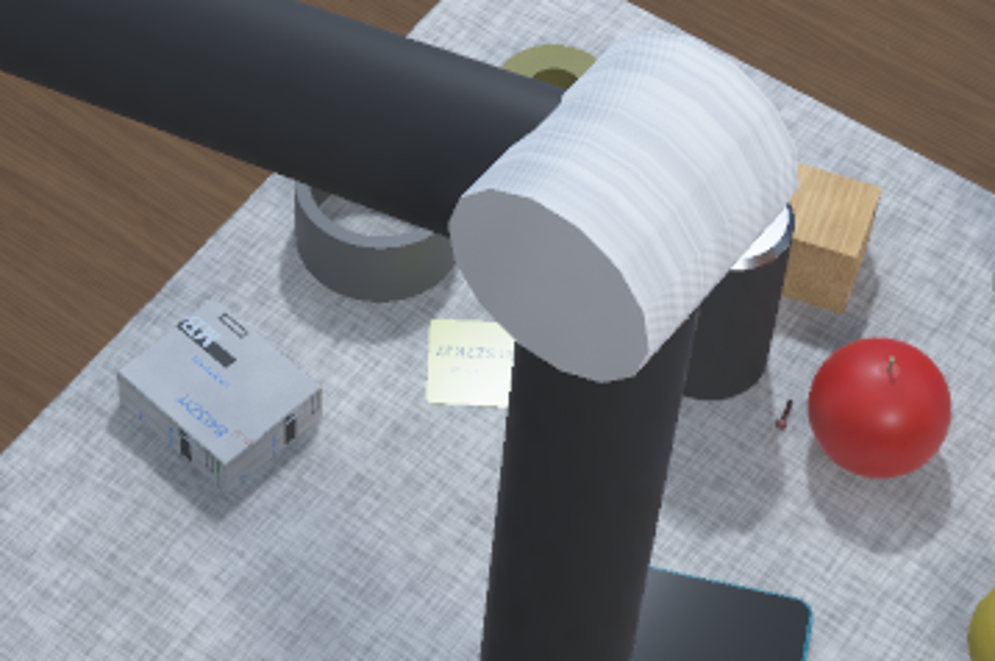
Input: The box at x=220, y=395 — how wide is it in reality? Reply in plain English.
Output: 9 cm wide.
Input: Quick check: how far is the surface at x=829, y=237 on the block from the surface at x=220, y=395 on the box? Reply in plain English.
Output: approx 33 cm
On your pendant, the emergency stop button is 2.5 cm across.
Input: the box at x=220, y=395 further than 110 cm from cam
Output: Yes
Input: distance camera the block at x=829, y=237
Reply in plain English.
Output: Depth: 153 cm.
